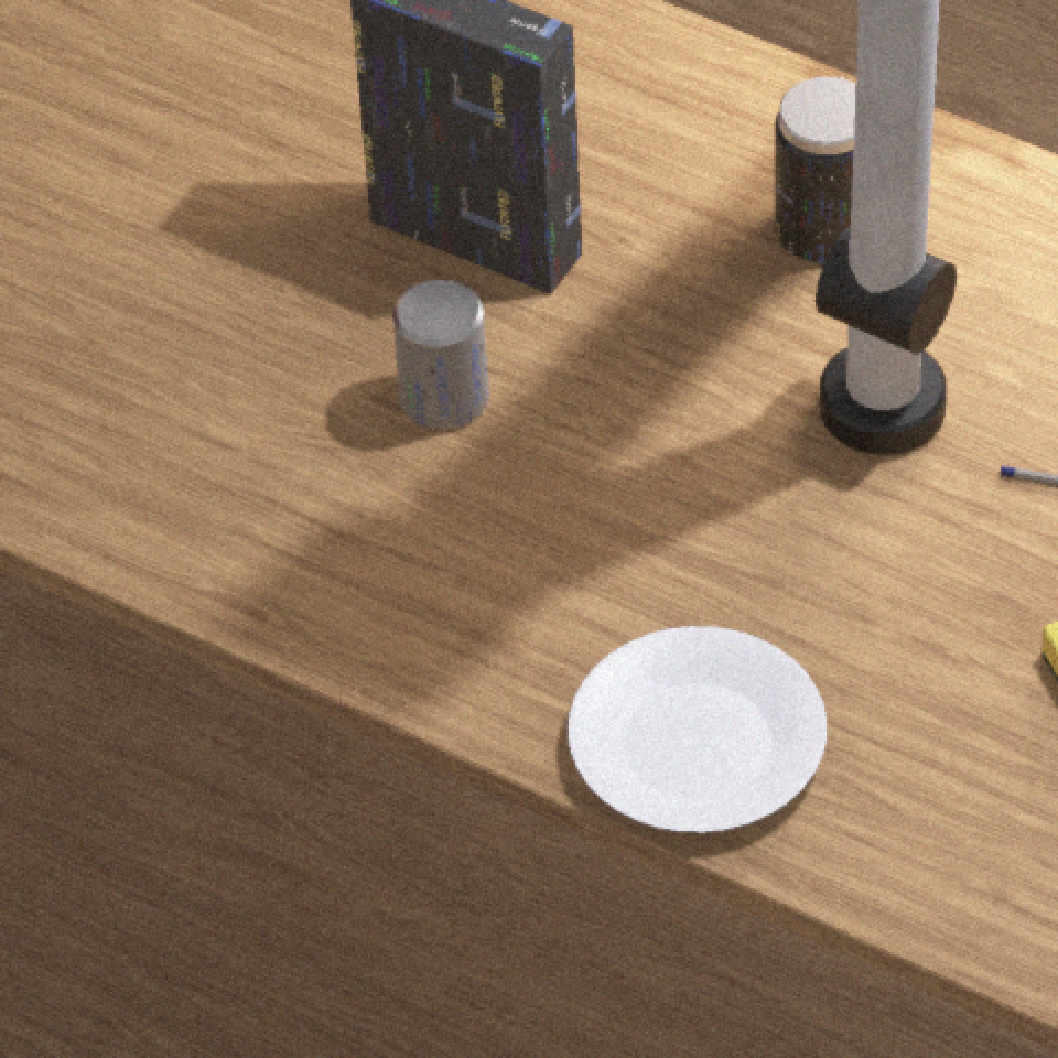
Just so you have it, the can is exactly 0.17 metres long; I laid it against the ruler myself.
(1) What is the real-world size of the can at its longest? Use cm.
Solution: 17 cm.
